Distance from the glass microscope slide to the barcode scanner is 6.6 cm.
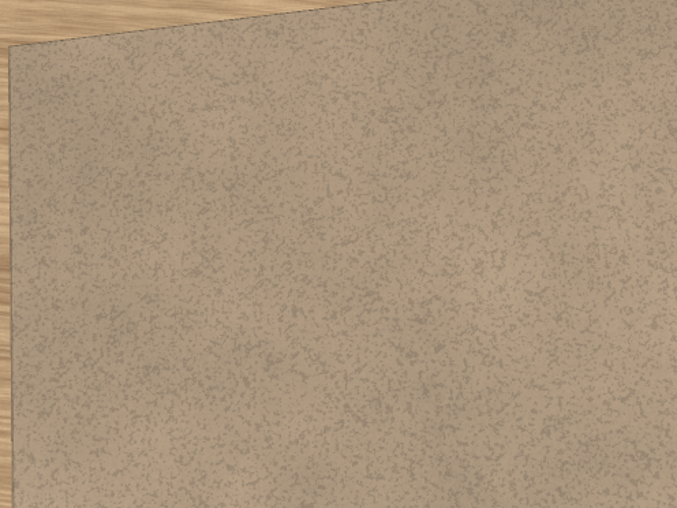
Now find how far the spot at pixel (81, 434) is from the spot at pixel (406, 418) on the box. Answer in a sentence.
The segment joining the spot at pixel (406, 418) on the box and the spot at pixel (81, 434) has a length of 7.3 cm.

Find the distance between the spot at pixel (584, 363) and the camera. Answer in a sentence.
Seen from the camera, the spot at pixel (584, 363) lies at a depth of 37.6 cm.

